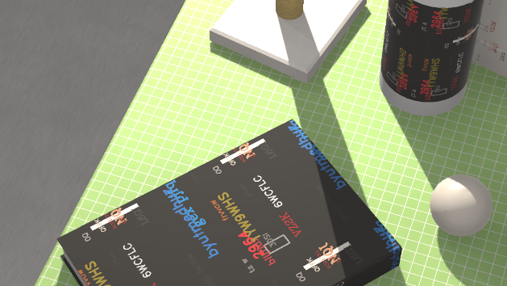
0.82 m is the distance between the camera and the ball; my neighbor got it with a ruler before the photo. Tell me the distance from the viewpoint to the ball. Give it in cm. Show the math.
Depth = 82.0 cm (your figure)
No estimate is needed, so the answer is 82.0 cm.
